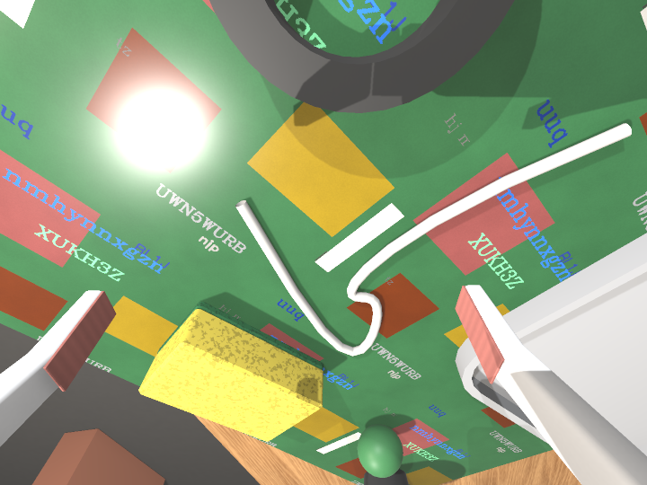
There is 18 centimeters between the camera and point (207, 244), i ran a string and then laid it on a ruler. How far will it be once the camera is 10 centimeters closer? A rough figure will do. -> 8 centimeters.
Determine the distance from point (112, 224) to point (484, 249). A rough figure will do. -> 20 centimeters.
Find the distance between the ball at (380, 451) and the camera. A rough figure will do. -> 26 centimeters.
